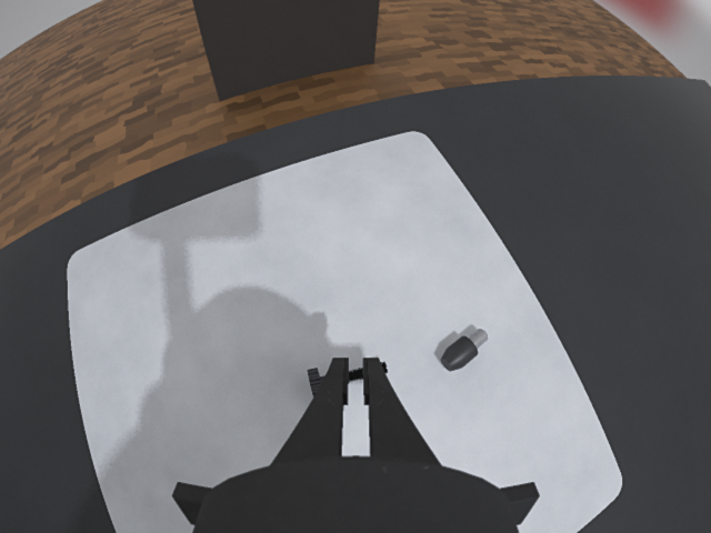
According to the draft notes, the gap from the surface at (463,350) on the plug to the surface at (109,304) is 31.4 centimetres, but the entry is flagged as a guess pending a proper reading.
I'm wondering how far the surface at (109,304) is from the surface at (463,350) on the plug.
Around 25.5 centimetres.
